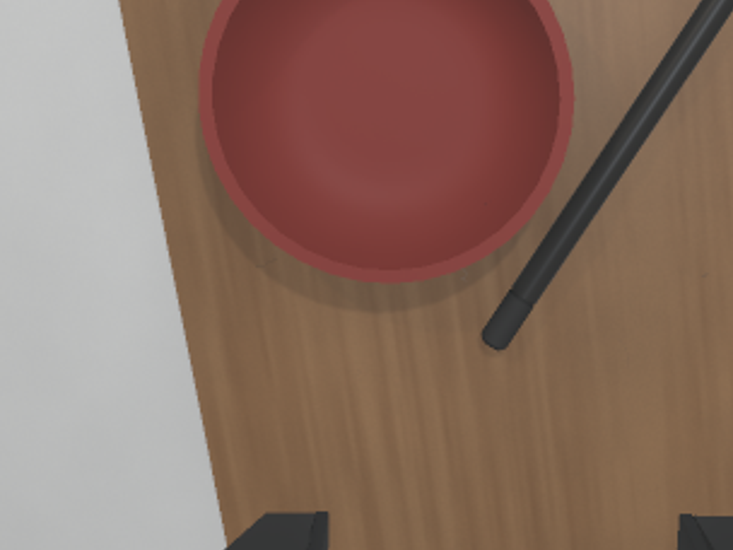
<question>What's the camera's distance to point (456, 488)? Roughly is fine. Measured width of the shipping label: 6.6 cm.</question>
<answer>Close to 29 cm.</answer>
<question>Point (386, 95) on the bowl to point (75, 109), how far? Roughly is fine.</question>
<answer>7 cm or so.</answer>
